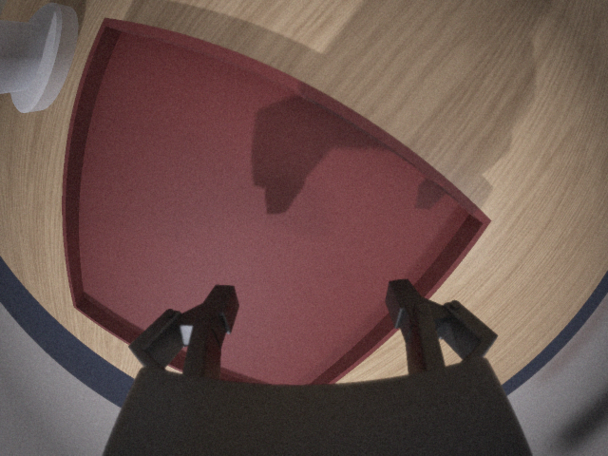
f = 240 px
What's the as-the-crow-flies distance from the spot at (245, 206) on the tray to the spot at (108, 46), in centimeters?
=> About 13.5 centimeters.
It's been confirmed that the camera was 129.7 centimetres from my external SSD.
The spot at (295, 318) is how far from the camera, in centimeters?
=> About 16.5 centimeters.
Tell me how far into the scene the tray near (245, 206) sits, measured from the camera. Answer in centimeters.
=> About 12.9 centimeters.
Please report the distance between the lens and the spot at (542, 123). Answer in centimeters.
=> About 10.2 centimeters.
